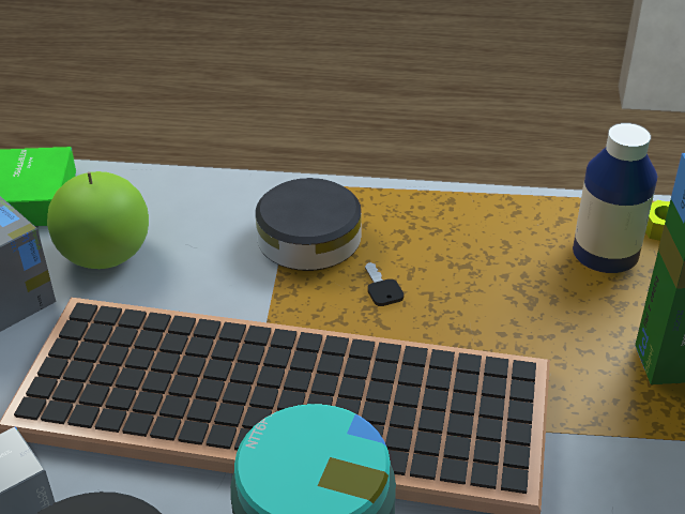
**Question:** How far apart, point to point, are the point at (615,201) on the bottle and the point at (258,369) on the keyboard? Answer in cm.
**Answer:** 29.3 cm

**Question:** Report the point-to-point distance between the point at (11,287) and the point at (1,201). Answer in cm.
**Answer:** 6.6 cm

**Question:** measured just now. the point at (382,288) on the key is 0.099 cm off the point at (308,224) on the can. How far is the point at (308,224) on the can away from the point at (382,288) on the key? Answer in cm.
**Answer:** 0.099 cm can't be right. It looks like about 7.7 cm.

